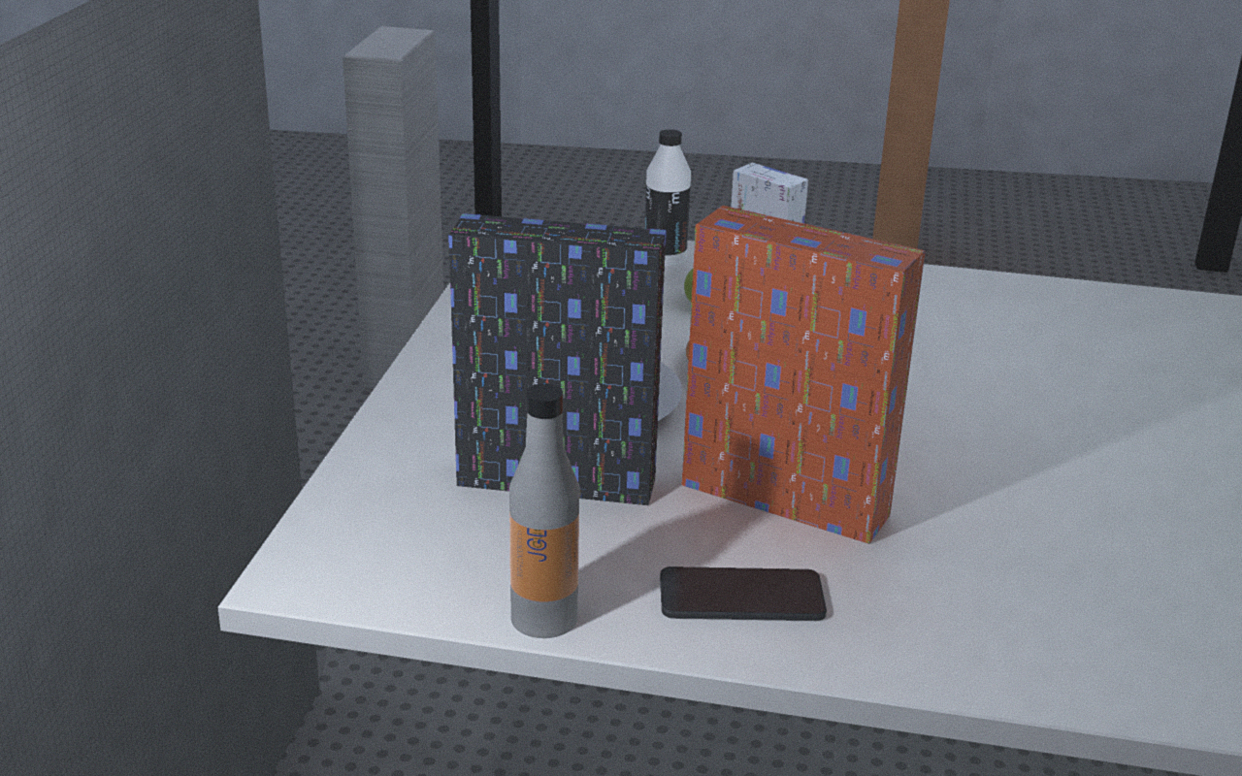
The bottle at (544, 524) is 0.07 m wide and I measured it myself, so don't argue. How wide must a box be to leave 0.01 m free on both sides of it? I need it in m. 0.09
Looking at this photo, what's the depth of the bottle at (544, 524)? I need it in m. 1.53
